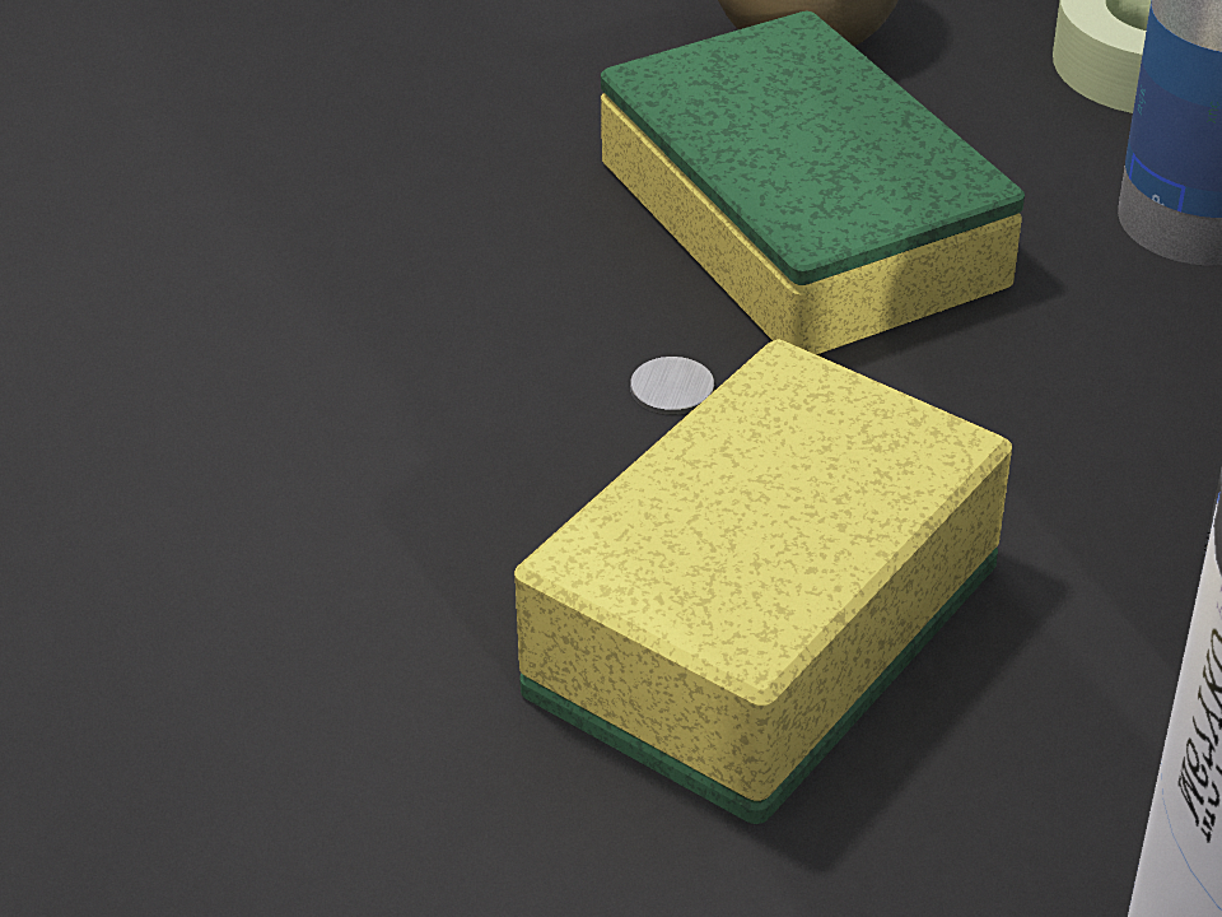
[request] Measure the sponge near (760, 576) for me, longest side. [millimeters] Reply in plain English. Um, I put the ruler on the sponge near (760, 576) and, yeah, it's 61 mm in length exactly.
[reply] 61 mm.
